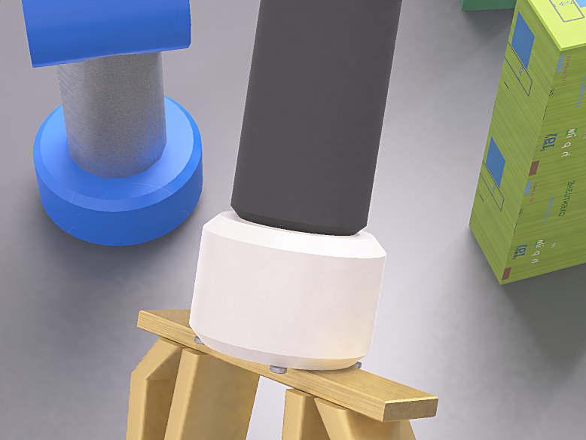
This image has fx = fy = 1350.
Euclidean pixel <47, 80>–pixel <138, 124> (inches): 5.2
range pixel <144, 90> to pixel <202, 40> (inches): 6.1
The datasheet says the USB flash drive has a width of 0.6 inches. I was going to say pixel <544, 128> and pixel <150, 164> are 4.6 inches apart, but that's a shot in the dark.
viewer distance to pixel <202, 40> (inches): 30.3
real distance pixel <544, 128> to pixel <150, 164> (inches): 7.7
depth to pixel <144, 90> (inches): 24.4
